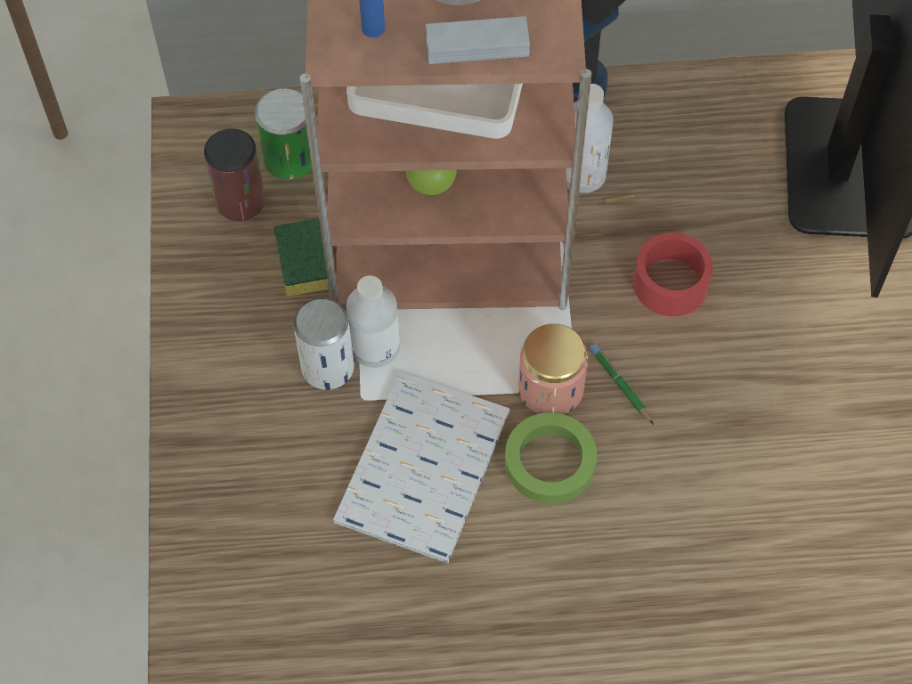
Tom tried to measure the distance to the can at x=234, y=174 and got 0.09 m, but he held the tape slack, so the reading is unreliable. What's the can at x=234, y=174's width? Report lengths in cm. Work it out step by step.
Distance from the camera ~ 214.5 cm
Edge pixels: (211, 179), (259, 169)
Apparent size = sqrt((259 - 211)**2 + (179 - 169)**2) = 49 px
Focal length ~ 1680 px
Actual size = distance from the camera * apparent size / focal length = 214.5 * 49 / 1680 = 6.3 cm
